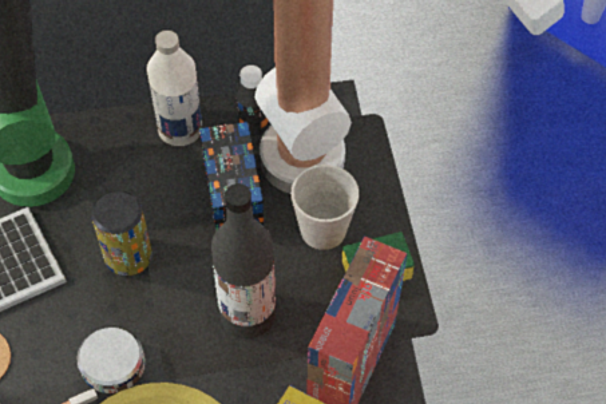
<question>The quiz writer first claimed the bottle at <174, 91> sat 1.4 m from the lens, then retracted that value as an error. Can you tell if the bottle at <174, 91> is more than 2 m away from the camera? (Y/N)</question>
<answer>N</answer>
